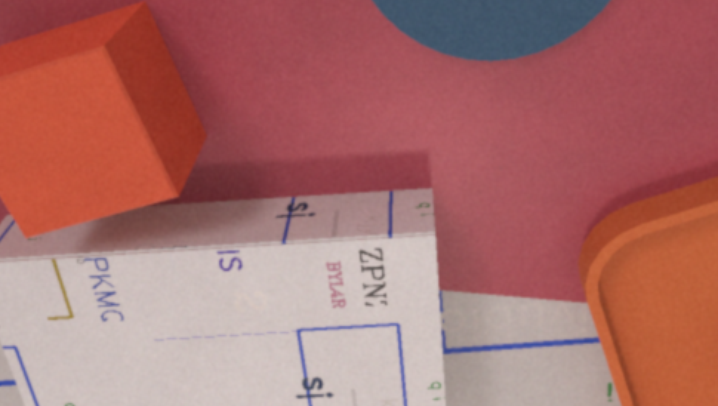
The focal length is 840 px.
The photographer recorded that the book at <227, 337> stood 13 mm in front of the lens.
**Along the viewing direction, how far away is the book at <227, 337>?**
I think there's been a mix-up: it looks like 342 mm, not 13 mm.

